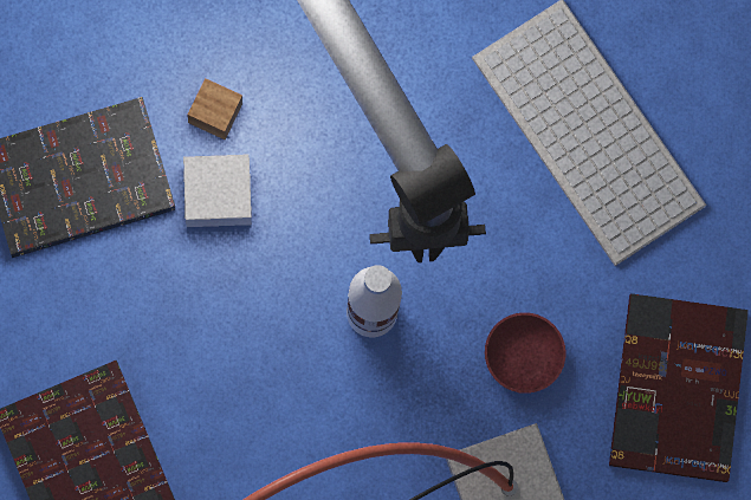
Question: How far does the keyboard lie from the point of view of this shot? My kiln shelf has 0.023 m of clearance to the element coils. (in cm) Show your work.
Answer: Physical span ≈ 13.0 cm
Endpoints: (543, 162), (633, 101)
Span in pixels = √((633 - 543)² + (162 - 101)²) = 109 px
Focal length ≈ 3380 px
Depth = focal length × physical span / span in pixels = 3380 × 13.0 / 109 = 403.1 cm
